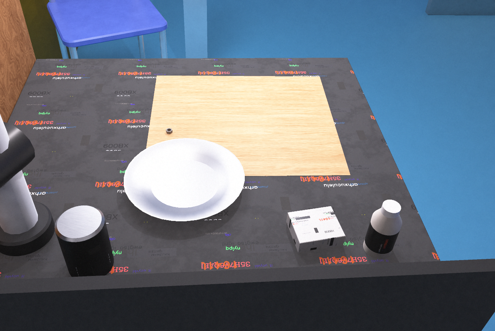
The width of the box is 3.5 in.
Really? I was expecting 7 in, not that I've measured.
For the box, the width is 3.5 in.
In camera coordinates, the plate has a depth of 38.4 in.
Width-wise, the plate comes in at 9.2 in.
